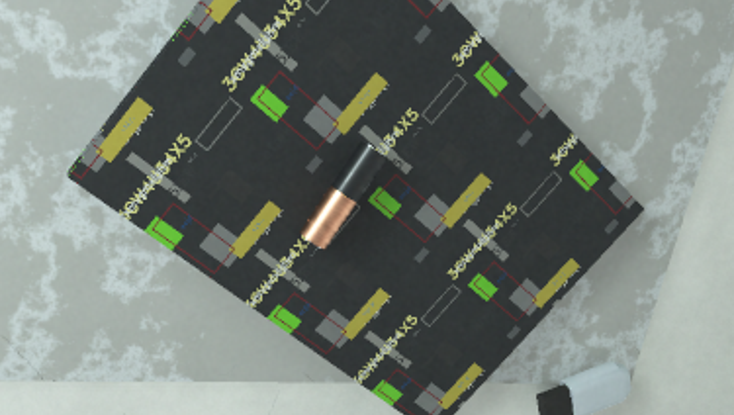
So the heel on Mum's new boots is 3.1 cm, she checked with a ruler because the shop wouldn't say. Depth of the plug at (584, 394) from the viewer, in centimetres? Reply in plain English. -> It's 45cm away.
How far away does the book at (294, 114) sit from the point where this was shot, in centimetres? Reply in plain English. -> It's 35.2cm away.
